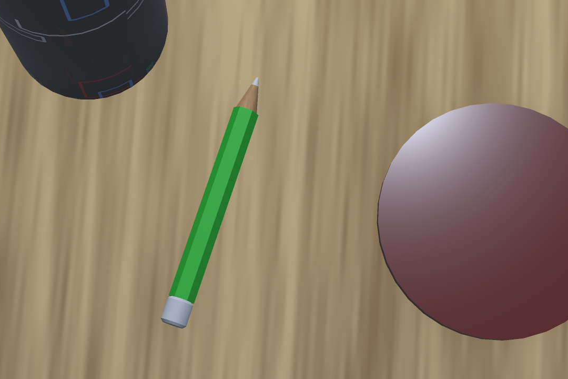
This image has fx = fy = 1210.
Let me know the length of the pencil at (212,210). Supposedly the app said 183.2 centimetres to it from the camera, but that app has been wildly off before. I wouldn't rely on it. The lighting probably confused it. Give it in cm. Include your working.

Distance ~ 45.4 cm
Edges: (172, 325), (258, 77)
Span in pixels = sqrt((258 - 172)**2 + (325 - 77)**2) = 262 px
Real span = distance * span in pixels / focal length = 45.4 * 262 / 1210 = 9.8 cm
